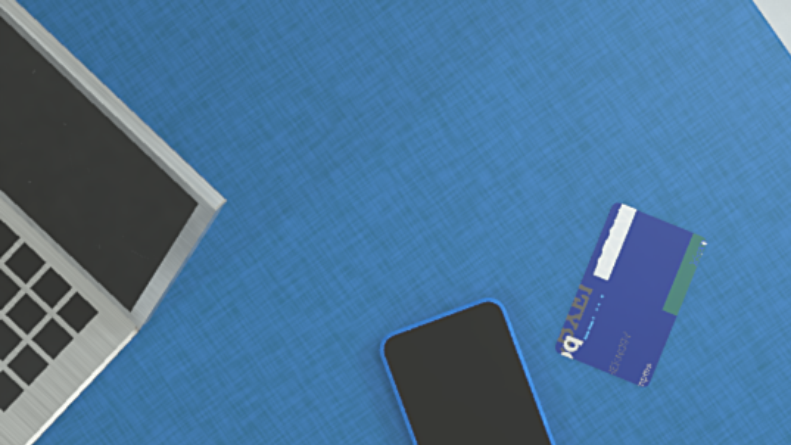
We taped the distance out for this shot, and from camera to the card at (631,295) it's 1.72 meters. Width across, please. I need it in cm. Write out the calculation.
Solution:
Depth ≈ 172.0 cm (from the question)
Opposite edges: (583, 275), (676, 313)
Span in the image = √((676 - 583)² + (313 - 275)²) = 100 px
Focal length ≈ 3240 px
Physical span = depth · span in the image / focal length = 172.0 · 100 / 3240 = 5.3 cm
